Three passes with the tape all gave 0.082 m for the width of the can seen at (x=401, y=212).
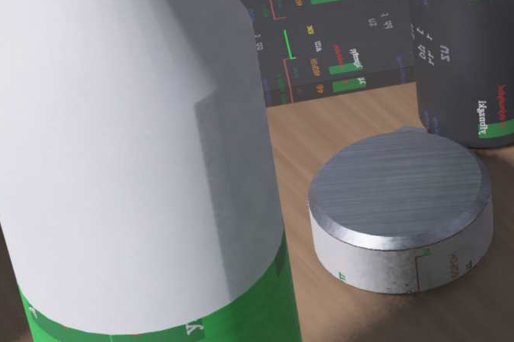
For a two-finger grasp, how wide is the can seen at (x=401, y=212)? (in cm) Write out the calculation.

True size = 8.2 cm (from the question)
So the width is 8.2 cm.
